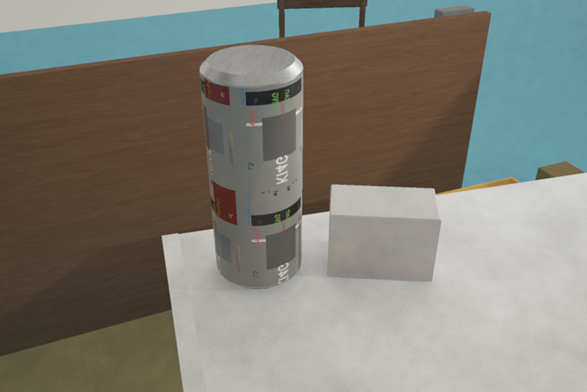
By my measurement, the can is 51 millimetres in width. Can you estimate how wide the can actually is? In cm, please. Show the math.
Real span ≈ 5.1 cm (your figure)
So the width is 5.1 cm.
